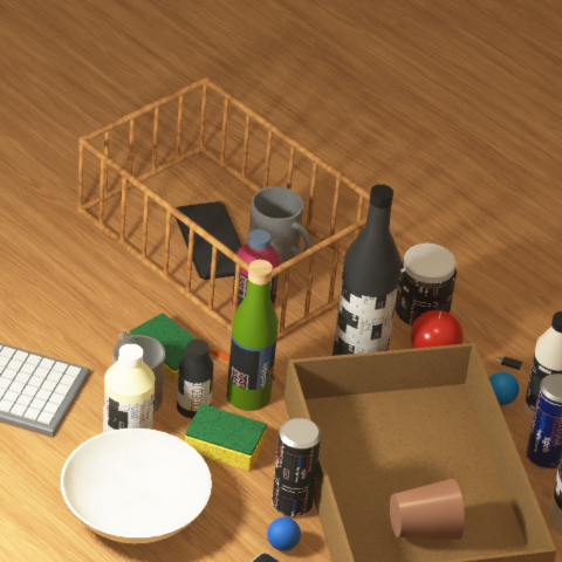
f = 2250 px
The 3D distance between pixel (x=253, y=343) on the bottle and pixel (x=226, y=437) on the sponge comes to 13 cm.
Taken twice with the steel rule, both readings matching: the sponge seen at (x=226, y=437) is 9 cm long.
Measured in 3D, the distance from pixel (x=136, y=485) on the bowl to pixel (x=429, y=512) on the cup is 35 cm.
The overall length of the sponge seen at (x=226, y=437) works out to 9 cm.
